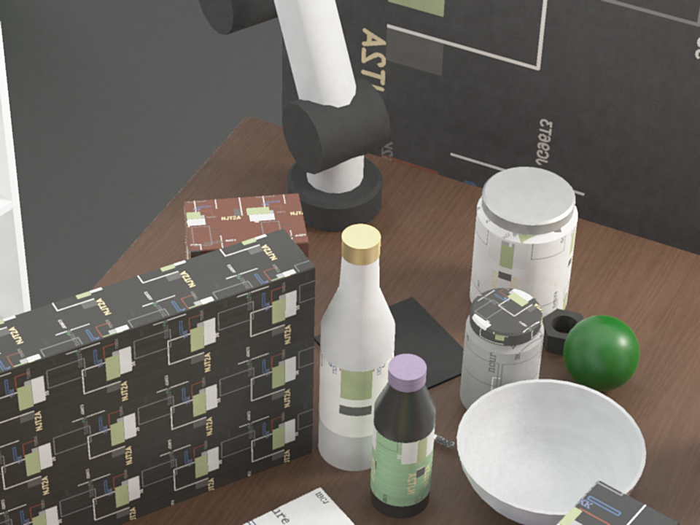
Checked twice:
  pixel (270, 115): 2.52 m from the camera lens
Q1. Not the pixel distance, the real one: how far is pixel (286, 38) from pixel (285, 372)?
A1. ~0.31 m

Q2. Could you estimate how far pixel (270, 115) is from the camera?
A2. 2.52 m

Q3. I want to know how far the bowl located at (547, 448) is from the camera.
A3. ~1.36 m

